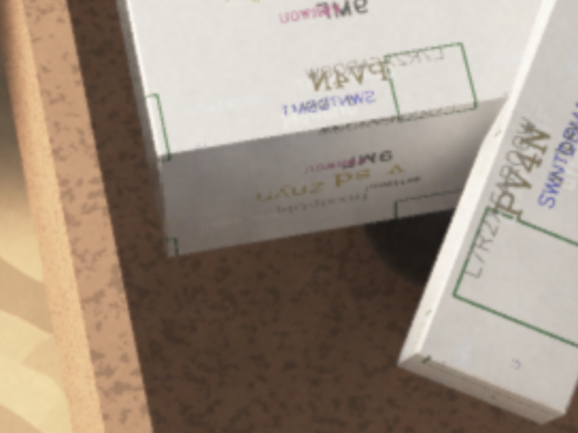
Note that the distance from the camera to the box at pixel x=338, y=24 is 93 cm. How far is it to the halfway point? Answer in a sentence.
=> It works out to 46.5 cm.
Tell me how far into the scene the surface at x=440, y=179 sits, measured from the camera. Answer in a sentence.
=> The camera is 95 cm from the surface at x=440, y=179.
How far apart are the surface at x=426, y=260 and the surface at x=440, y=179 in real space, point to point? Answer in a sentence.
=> It comes to 7.9 cm.
